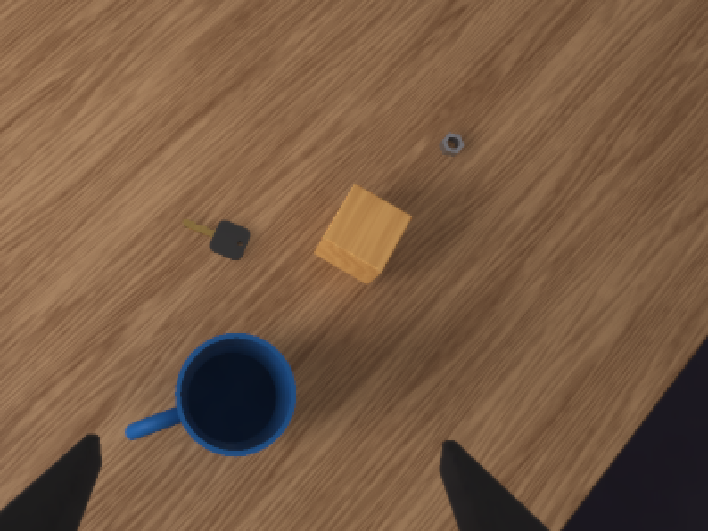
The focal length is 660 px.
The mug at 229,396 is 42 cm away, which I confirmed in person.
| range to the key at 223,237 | 44 cm. |
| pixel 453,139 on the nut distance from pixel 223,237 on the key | 18 cm. |
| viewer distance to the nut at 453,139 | 49 cm. |
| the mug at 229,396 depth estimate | 42 cm. |
